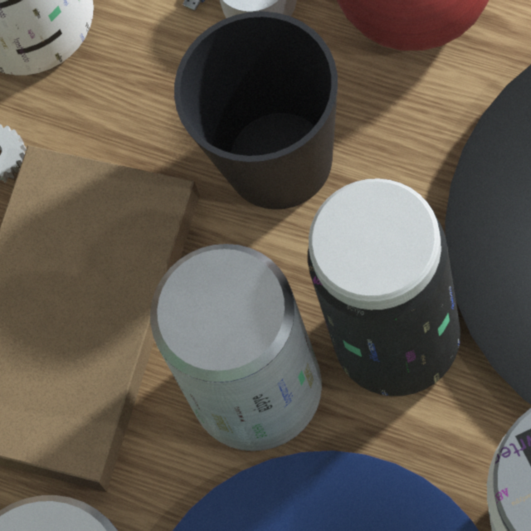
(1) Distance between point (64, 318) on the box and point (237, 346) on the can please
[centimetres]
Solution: Approx. 15.4 centimeters.
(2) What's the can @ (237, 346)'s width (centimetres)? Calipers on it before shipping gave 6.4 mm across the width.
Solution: I think there's been a mix-up: it looks like 6.4 centimeters, not 6.4 mm.
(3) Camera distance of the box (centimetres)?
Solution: Approx. 112 centimeters.
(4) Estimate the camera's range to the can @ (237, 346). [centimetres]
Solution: Approx. 99.4 centimeters.
